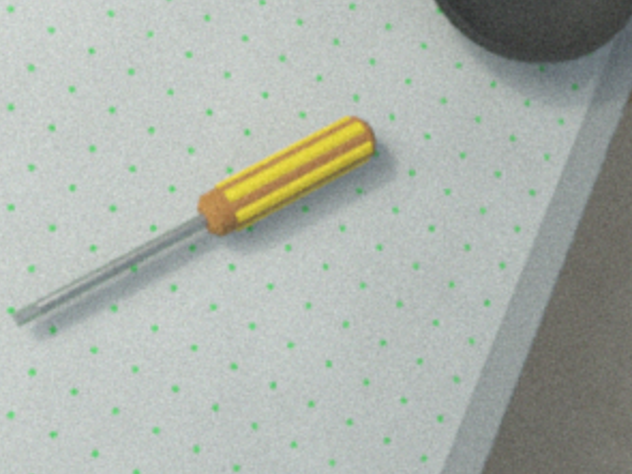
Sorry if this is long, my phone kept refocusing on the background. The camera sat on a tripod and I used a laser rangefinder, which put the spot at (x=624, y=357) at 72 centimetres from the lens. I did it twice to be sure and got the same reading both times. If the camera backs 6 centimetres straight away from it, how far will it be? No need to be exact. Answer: 78 centimetres
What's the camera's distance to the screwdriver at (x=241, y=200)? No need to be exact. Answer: 26 centimetres
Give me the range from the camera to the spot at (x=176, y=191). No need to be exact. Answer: 26 centimetres
